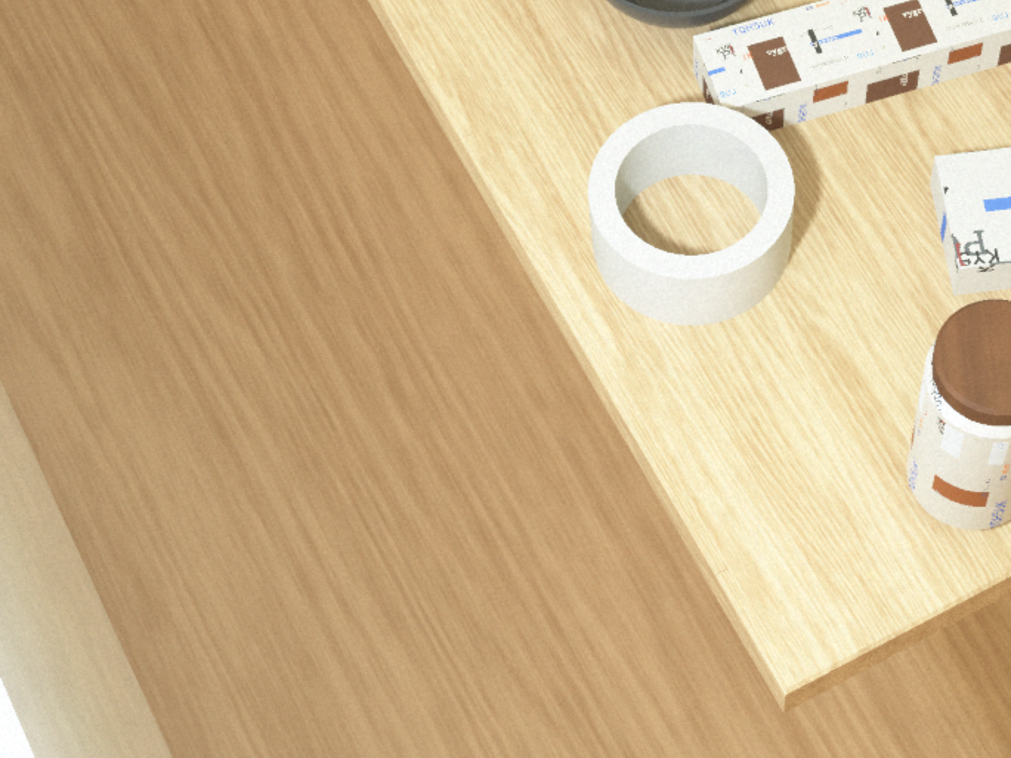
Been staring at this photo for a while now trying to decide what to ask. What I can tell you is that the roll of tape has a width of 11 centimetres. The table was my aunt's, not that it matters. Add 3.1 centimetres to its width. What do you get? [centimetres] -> It works out to 14.1 centimetres.
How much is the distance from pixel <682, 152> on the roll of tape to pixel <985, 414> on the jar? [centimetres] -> I get 28.8 centimetres.
